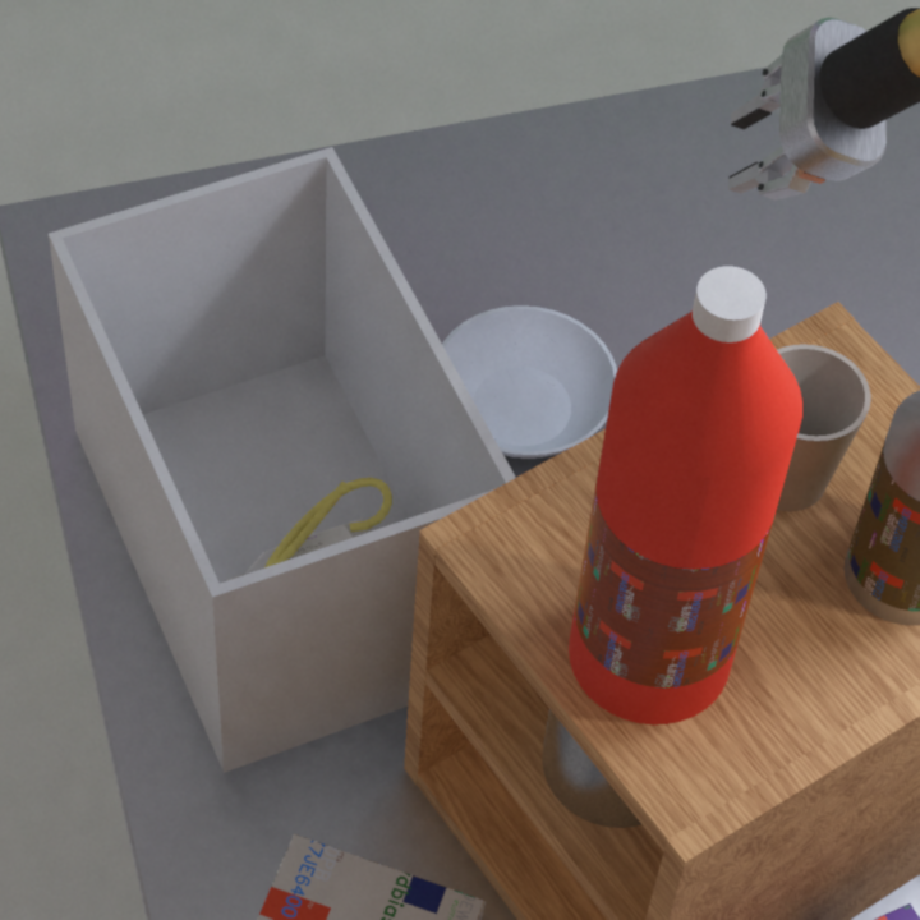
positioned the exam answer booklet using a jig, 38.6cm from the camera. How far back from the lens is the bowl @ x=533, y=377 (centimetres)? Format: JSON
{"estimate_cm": 176.3}

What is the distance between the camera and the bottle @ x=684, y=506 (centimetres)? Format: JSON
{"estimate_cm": 111}

